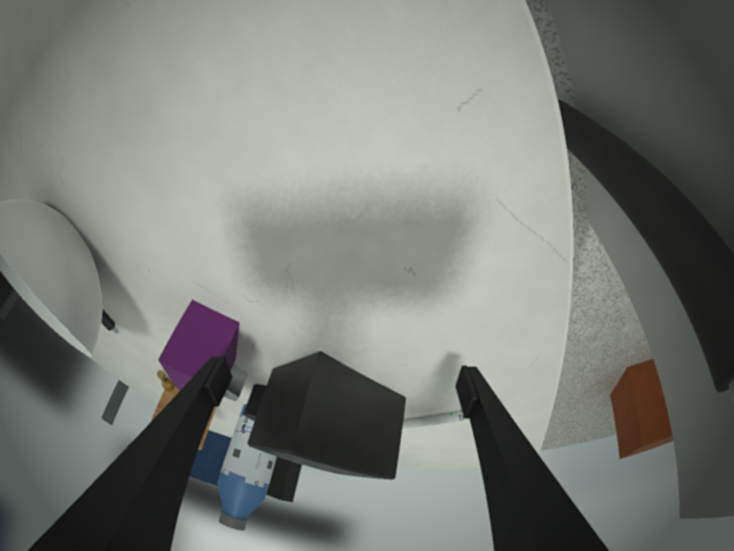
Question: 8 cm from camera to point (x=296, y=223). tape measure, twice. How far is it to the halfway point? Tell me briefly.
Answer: That comes to 4 cm.

